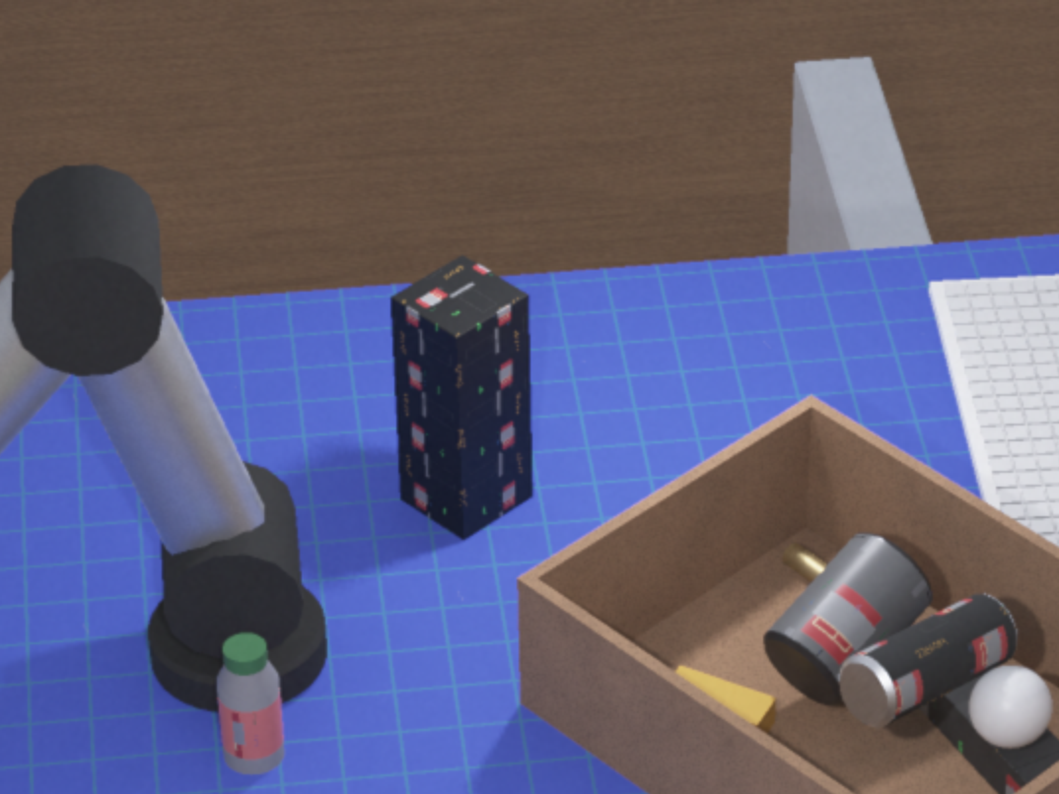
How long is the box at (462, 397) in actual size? about 0.7 ft
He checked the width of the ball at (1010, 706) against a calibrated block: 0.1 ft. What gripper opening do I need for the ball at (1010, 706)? 0.1 ft
